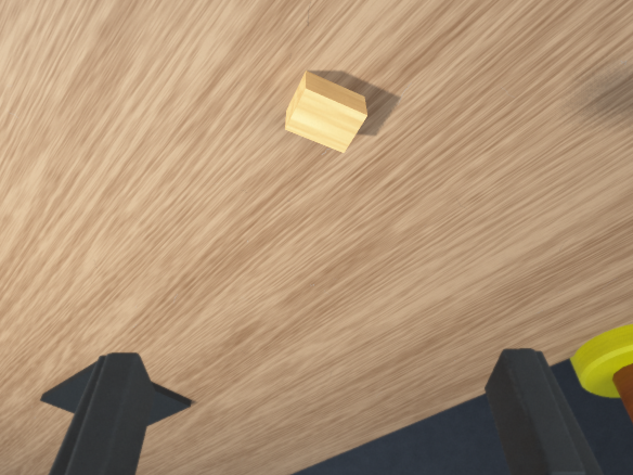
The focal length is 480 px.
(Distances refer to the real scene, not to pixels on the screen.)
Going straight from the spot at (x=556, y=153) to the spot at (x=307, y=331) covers 22.4 centimetres.
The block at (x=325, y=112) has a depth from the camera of 22.9 centimetres.
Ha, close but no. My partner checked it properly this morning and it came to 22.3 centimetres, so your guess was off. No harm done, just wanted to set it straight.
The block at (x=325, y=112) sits 22.3 centimetres from the camera.
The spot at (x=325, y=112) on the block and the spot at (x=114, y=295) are 22.1 centimetres apart.
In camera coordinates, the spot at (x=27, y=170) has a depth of 26.7 centimetres.
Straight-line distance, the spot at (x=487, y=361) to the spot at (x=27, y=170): 37.2 centimetres.
